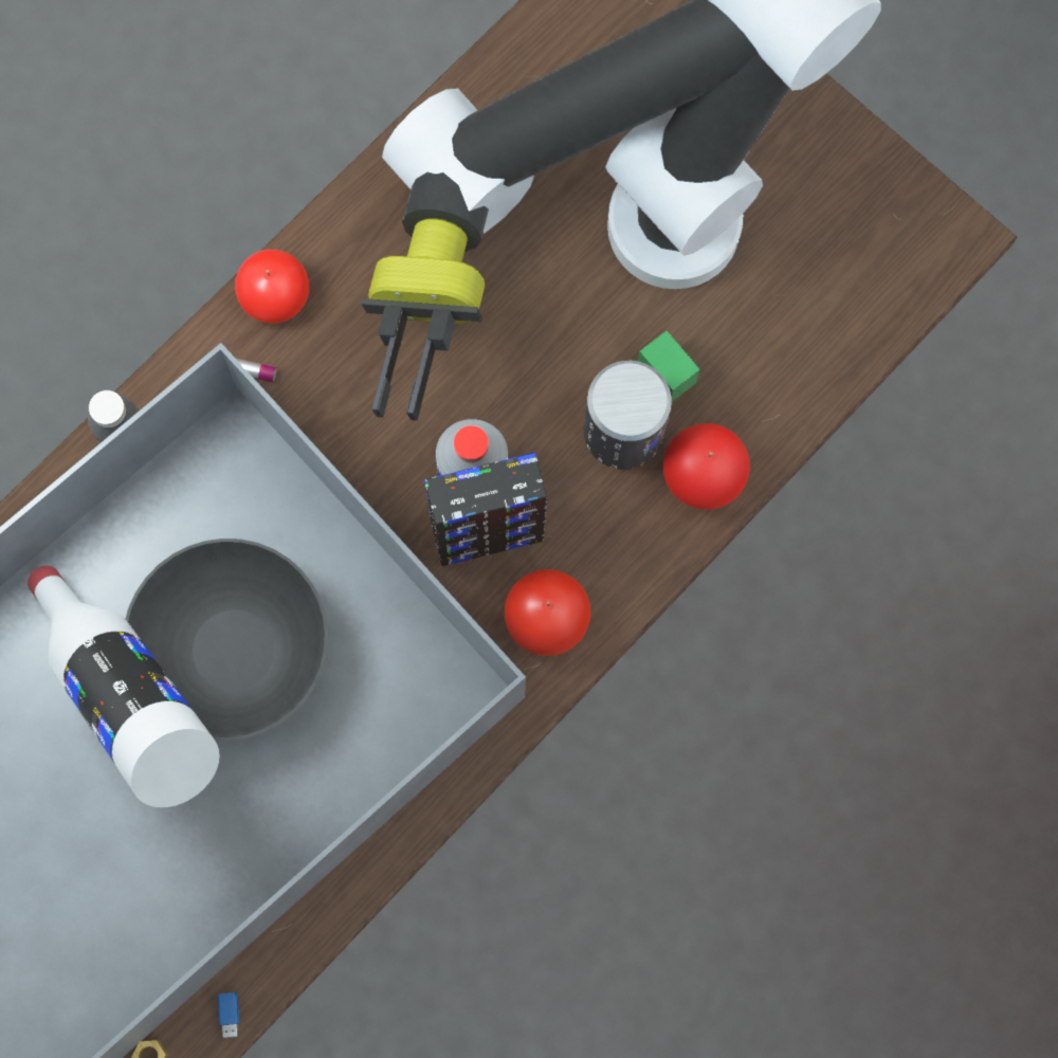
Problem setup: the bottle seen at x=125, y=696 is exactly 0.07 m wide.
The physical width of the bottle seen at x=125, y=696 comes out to 0.07 m.
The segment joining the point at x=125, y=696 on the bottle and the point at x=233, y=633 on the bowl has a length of 0.21 m.
